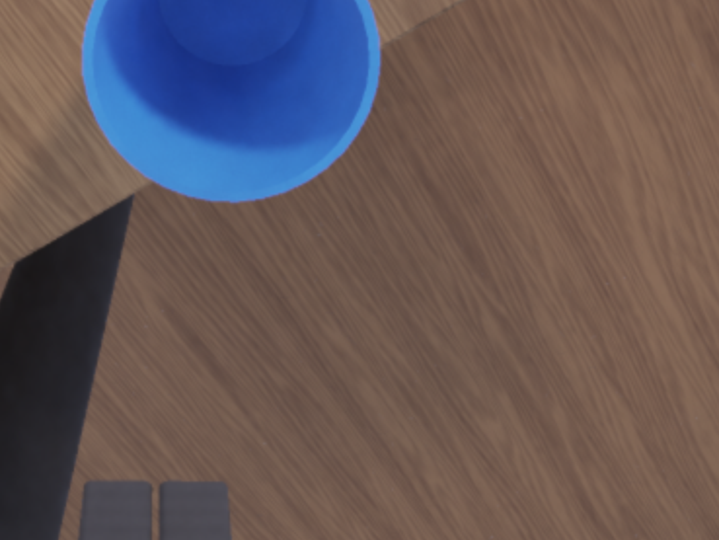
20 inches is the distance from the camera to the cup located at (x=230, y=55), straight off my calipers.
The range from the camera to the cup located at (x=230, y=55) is 20 inches.
